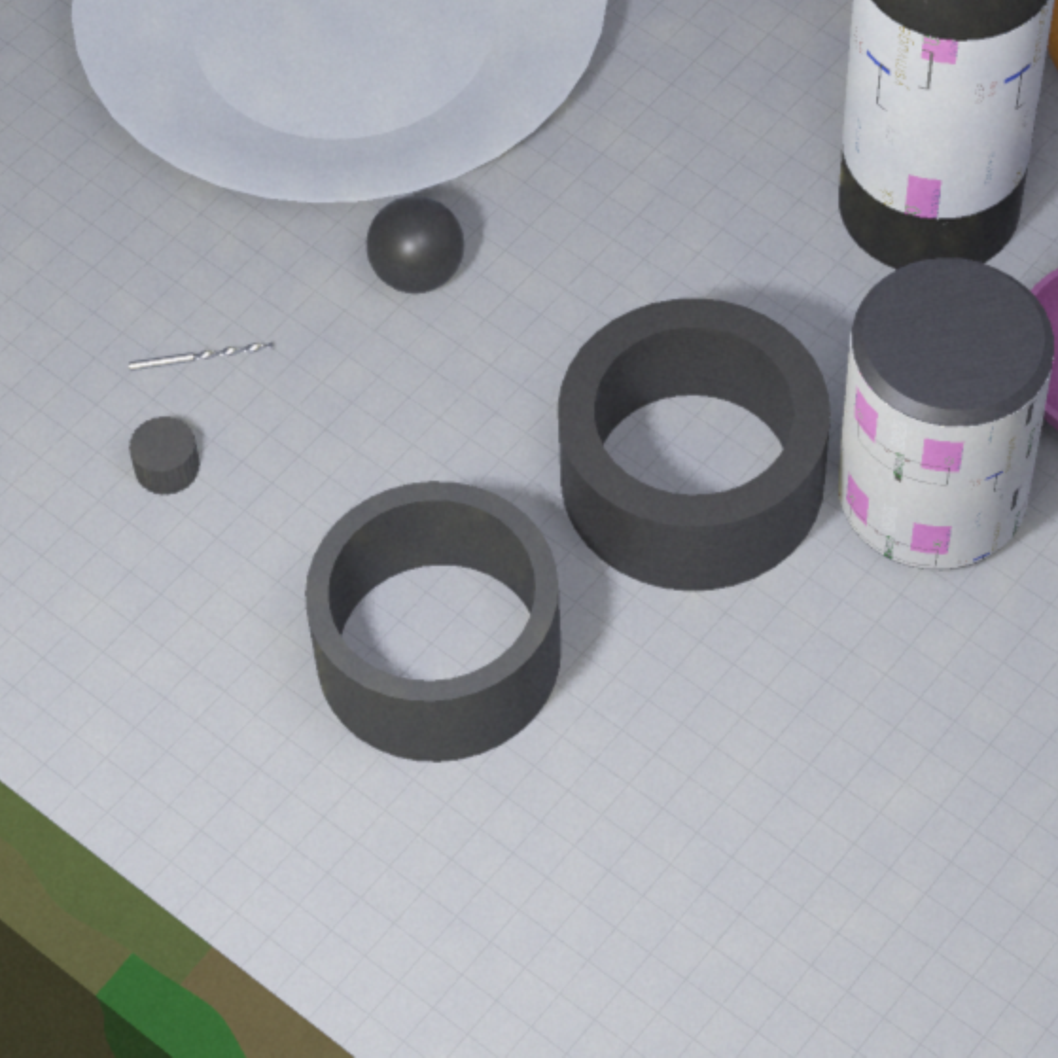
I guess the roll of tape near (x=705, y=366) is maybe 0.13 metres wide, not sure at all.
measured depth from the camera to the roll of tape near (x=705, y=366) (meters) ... 1.28
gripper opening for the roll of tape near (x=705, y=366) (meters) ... 0.1
